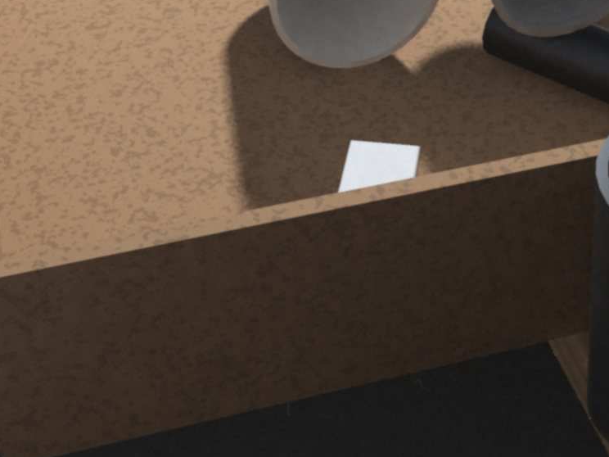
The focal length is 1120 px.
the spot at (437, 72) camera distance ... 47.4 cm
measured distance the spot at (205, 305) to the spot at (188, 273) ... 1.4 cm
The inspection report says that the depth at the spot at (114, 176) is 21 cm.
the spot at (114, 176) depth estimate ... 21 cm
